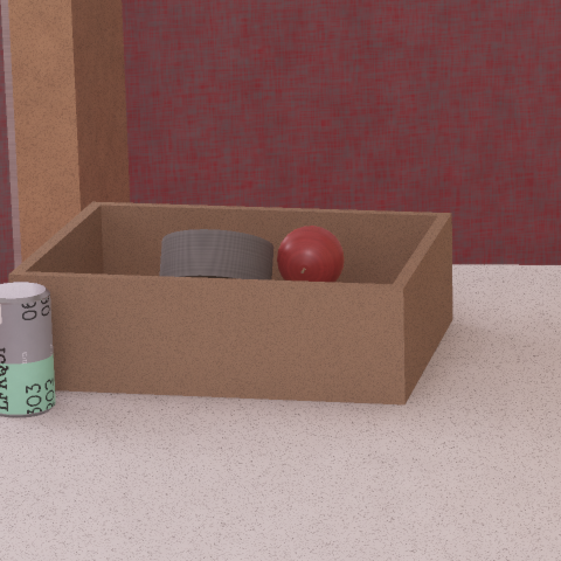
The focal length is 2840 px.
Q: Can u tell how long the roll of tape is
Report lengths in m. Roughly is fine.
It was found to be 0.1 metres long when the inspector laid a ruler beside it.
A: 0.1
